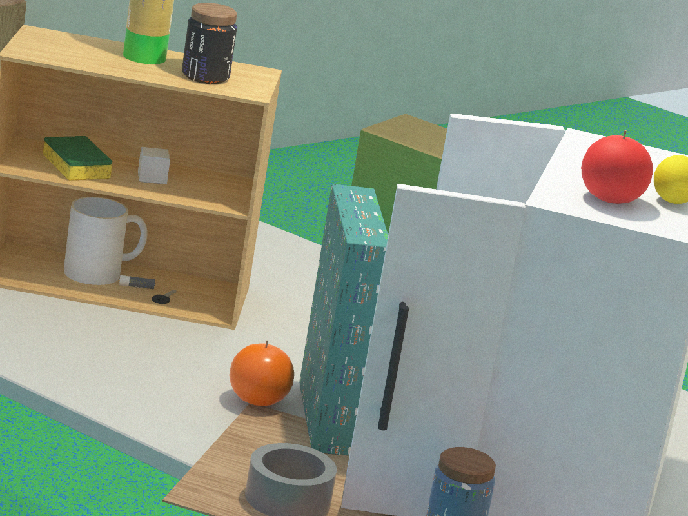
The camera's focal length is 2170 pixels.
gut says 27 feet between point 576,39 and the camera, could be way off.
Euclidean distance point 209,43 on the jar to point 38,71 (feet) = 1
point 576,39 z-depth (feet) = 23
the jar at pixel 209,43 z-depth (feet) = 10
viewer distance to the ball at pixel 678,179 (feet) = 8
